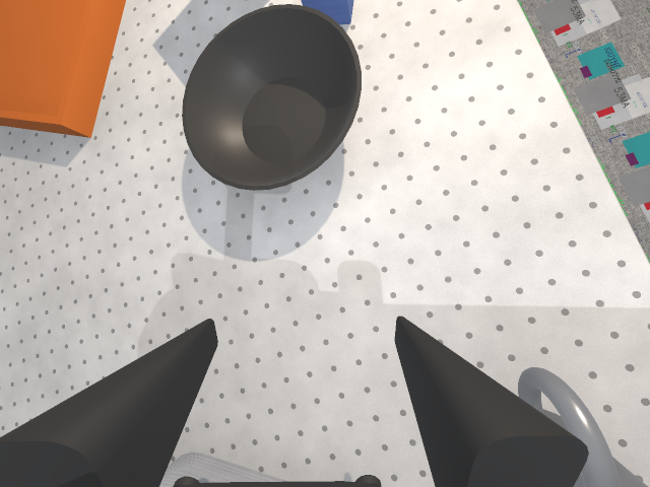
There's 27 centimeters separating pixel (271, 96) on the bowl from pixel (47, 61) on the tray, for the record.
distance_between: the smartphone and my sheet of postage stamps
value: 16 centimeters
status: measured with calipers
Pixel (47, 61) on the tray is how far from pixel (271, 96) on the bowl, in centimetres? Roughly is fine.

27 centimeters.

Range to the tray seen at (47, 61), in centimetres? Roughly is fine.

About 28 centimeters.

